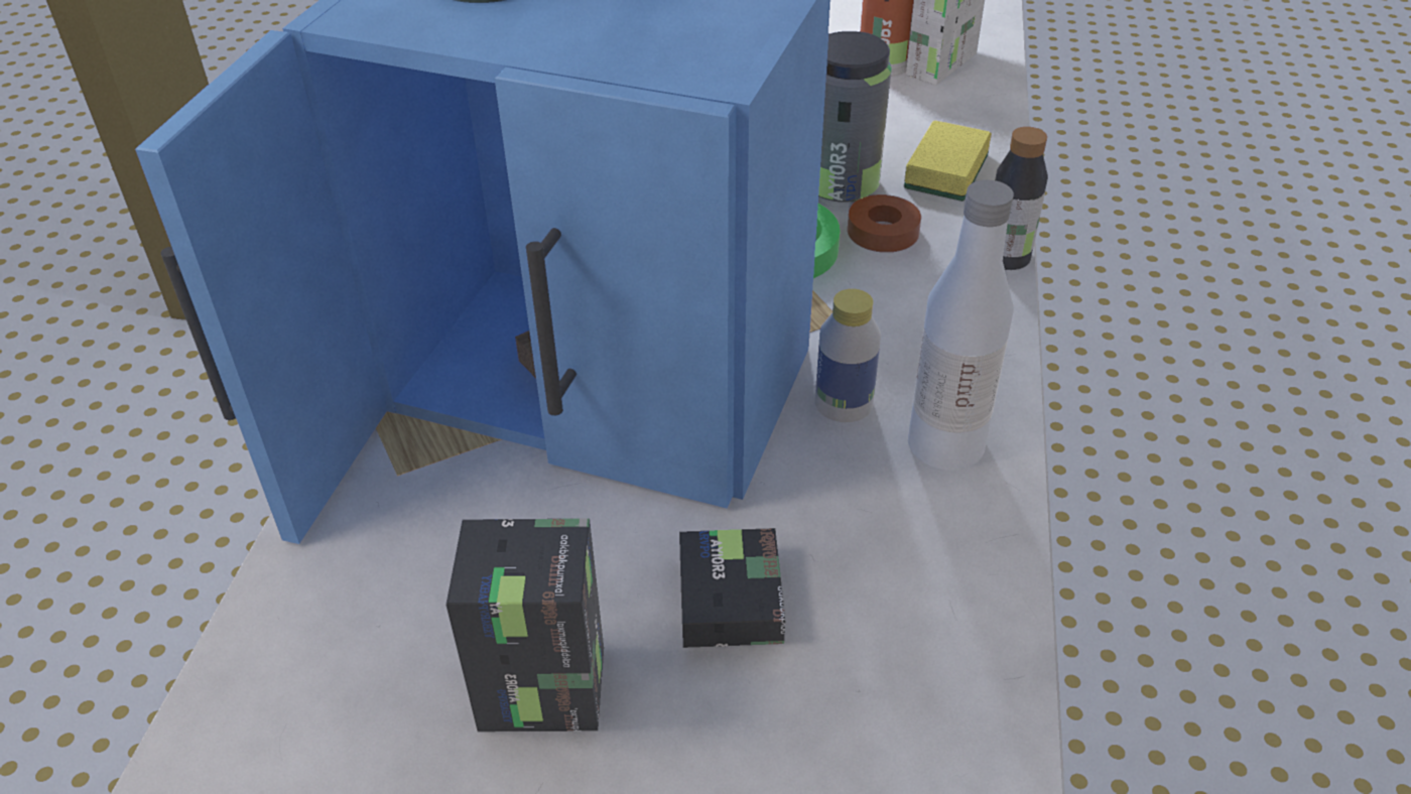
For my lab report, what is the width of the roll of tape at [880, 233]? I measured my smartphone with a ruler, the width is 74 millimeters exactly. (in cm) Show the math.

Depth ≈ 114.4 cm
Edge pixels: (847, 221), (919, 226)
Size in pixels = √((919 - 847)² + (226 - 221)²) = 72 px
Focal length ≈ 1220 px
Real size = depth × size in pixels / focal length = 114.4 × 72 / 1220 = 6.8 cm
